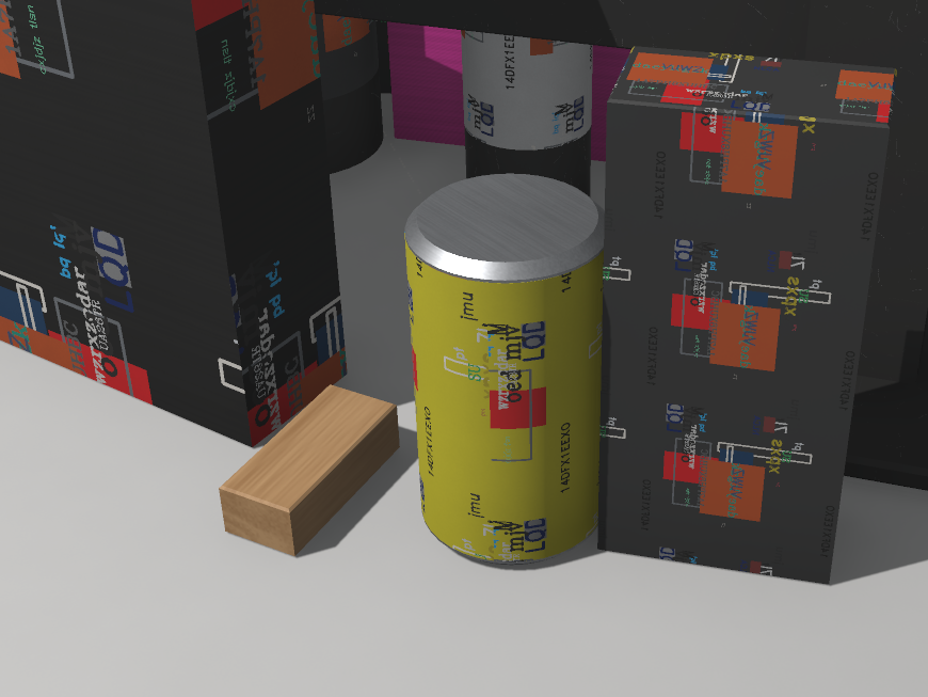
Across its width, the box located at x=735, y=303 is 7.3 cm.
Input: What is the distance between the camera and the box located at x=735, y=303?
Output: 44.5 cm
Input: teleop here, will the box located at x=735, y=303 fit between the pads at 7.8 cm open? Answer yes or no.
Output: yes
